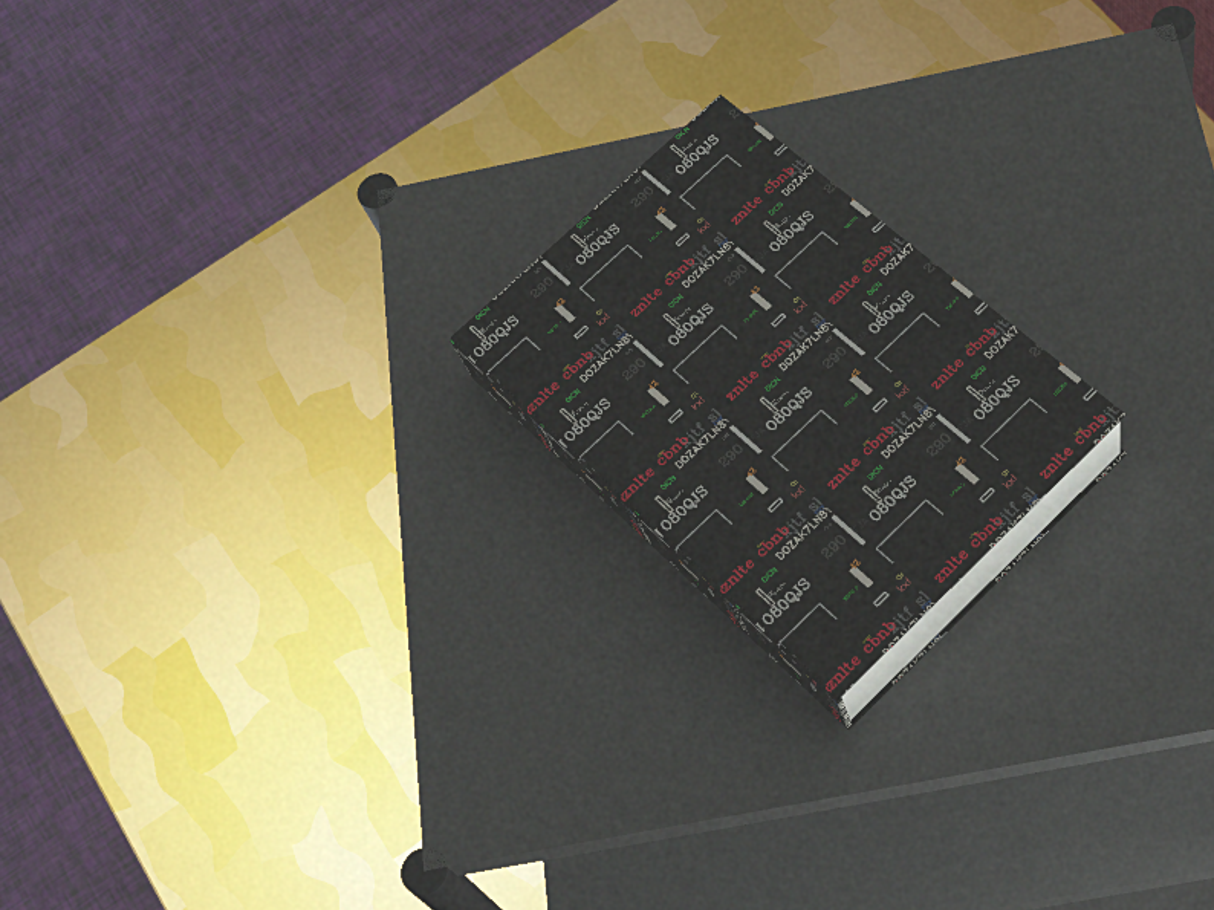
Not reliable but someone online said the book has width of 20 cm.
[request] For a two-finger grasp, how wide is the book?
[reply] 15.5 cm.
